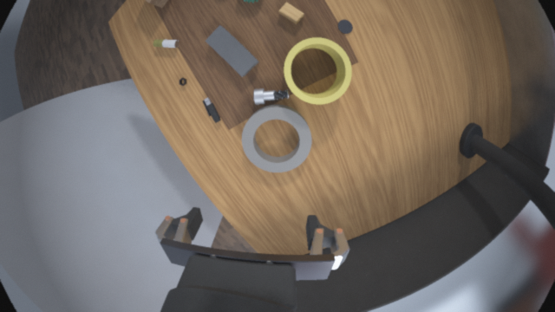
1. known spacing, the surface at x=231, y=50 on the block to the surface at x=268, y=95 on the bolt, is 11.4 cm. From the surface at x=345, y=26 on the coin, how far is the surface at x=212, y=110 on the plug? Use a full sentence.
Measured in 3D, the distance from the surface at x=345, y=26 on the coin to the surface at x=212, y=110 on the plug is 32.4 cm.
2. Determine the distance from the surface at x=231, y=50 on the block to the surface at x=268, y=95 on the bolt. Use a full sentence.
The vector from the surface at x=231, y=50 on the block to the surface at x=268, y=95 on the bolt has a length of 11.4 cm.
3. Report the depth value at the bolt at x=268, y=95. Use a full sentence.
The bolt at x=268, y=95 has a depth from the camera of 34.5 cm.
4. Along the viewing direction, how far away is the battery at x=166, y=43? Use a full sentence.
The depth of the battery at x=166, y=43 is 30.5 cm.
